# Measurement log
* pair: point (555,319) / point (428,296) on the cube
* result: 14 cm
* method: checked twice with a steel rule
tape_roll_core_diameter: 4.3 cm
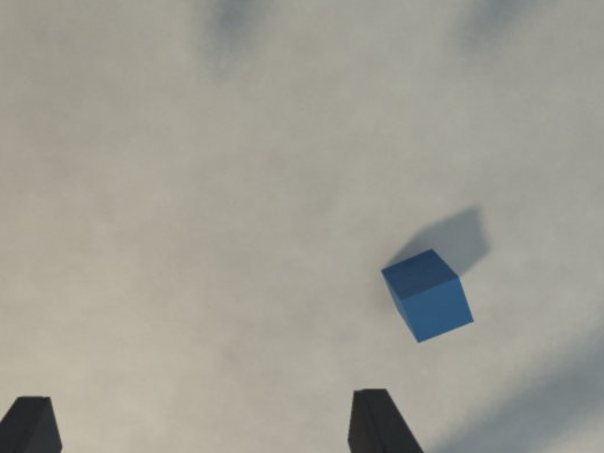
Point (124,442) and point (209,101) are 30 cm apart.
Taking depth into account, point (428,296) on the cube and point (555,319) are 14 cm apart.
